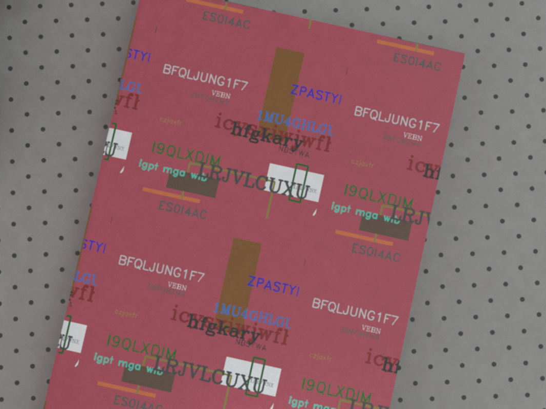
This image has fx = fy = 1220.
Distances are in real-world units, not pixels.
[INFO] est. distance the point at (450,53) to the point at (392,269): 11.1 cm.
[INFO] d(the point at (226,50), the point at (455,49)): 11.9 cm.
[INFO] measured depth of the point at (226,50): 60.6 cm.
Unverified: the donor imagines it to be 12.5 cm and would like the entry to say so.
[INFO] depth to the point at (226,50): 60.6 cm.
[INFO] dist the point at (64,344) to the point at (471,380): 20.3 cm.
